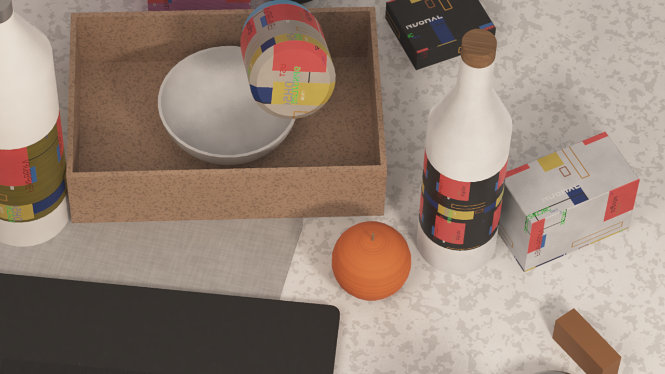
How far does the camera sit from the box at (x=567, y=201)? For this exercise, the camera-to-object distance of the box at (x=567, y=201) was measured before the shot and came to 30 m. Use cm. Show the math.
30 m can't be right, so I'll go by the picture.
True span ~ 14.2 cm
Opposite edges: (498, 229), (634, 171)
Span in pixels = sqrt((634 - 498)**2 + (229 - 171)**2) = 148 px
Focal length ~ 2290 px
Distance from the camera = focal length * true span / span in pixels = 2290 * 14.2 / 148 = 219.7 cm
